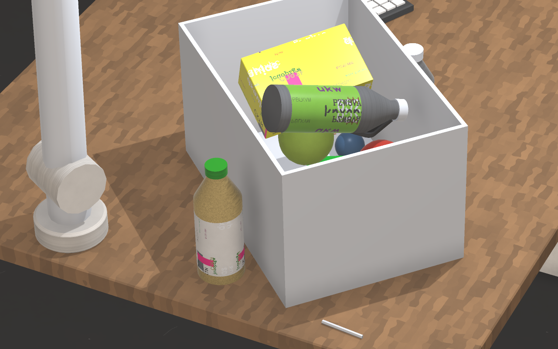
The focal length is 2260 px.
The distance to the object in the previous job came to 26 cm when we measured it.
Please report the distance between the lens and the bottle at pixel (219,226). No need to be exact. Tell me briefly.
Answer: Roughly 296 cm.
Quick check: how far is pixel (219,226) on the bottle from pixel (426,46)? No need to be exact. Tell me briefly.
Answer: They're about 64 cm apart.
